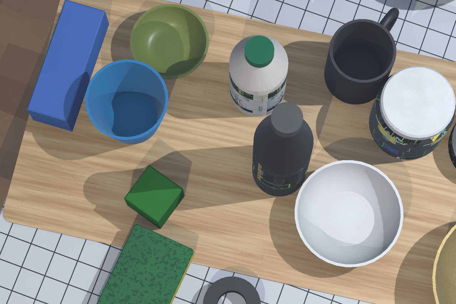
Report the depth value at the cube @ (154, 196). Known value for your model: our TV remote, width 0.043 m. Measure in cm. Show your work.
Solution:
Real size ≈ 5.3 cm
Opposite edges: (135, 182), (173, 210)
Size in the image = √((173 - 135)² + (210 - 182)²) = 47 px
Focal length ≈ 1260 px
Distance from the camera = focal length × real size / size in the image = 1260 × 5.3 / 47 = 142.1 cm
